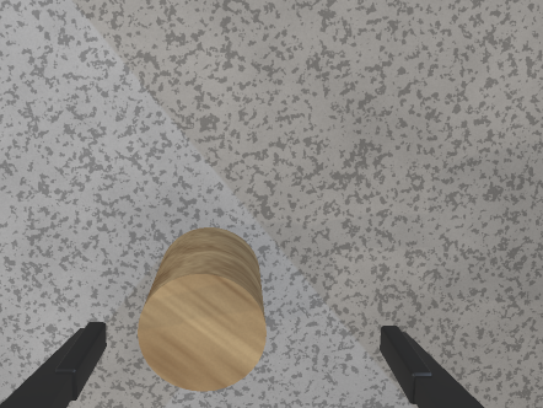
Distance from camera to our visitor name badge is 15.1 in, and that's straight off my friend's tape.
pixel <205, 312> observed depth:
6.7 in
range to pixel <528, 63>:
8.2 in
